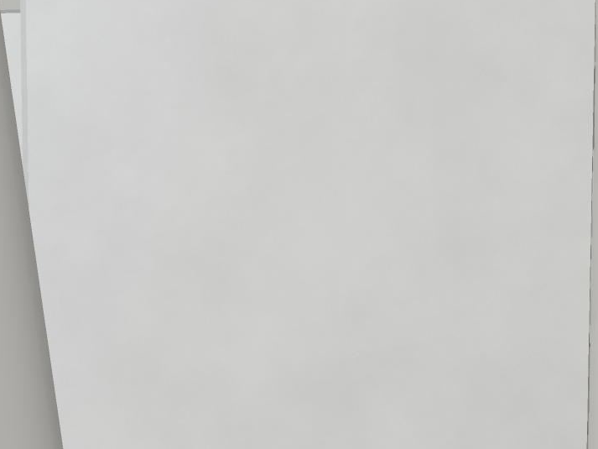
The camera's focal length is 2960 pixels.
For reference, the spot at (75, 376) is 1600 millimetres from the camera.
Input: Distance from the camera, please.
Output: 1600 millimetres
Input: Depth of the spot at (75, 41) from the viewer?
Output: ~1569 millimetres
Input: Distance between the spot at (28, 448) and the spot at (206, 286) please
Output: ~296 millimetres
